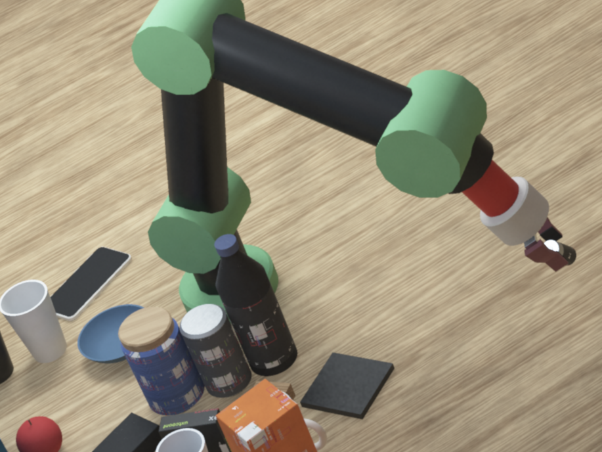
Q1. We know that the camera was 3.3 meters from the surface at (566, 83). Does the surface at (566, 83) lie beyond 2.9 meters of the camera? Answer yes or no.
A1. yes

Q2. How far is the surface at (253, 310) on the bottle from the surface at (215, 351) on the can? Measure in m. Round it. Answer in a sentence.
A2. The direct distance between the surface at (253, 310) on the bottle and the surface at (215, 351) on the can works out to 0.1 meters.

